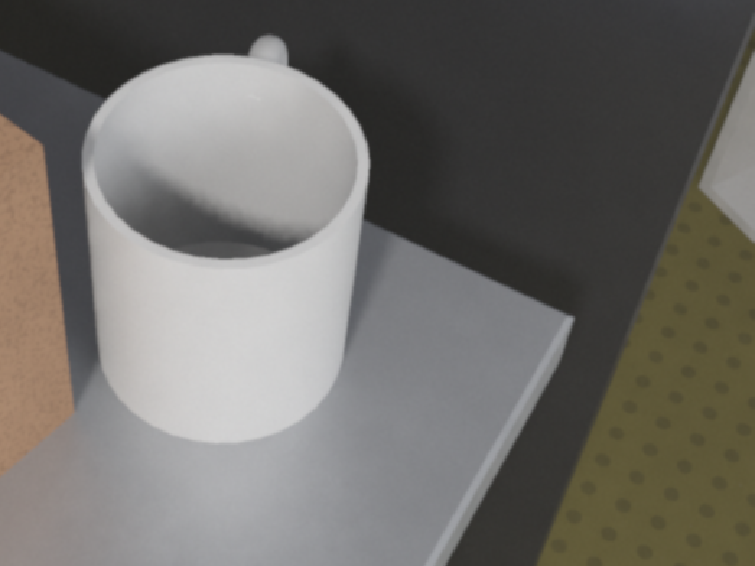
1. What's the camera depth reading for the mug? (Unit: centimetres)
about 47.3 cm
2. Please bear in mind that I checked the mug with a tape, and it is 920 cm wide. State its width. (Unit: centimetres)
That 920 cm doesn't fit this picture. I'd estimate 7.5 cm.
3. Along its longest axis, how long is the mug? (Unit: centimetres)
about 11.4 cm
